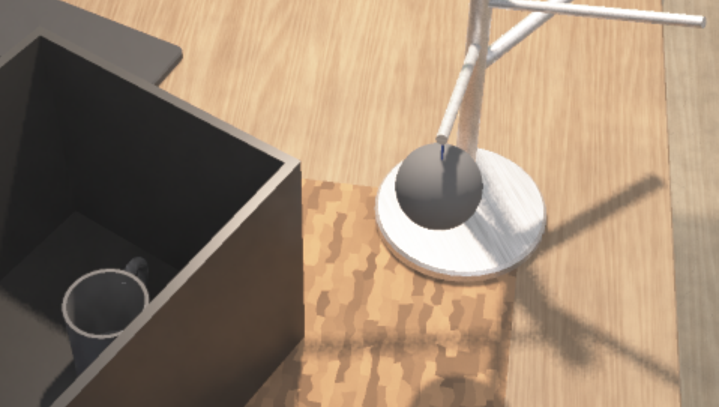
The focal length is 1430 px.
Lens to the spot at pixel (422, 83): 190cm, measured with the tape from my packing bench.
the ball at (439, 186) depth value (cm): 140.8
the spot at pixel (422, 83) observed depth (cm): 190
